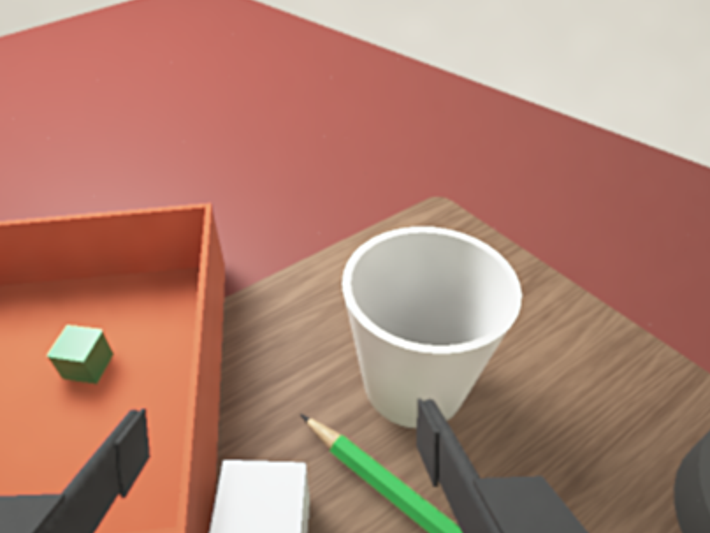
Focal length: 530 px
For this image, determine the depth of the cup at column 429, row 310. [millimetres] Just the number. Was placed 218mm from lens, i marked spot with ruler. 218
